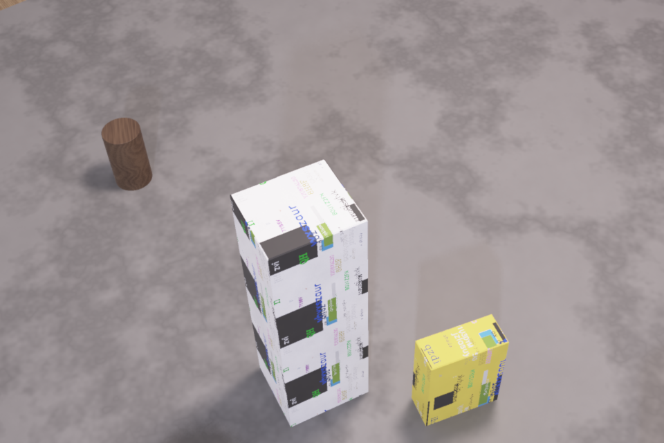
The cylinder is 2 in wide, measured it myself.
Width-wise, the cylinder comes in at 2 in.
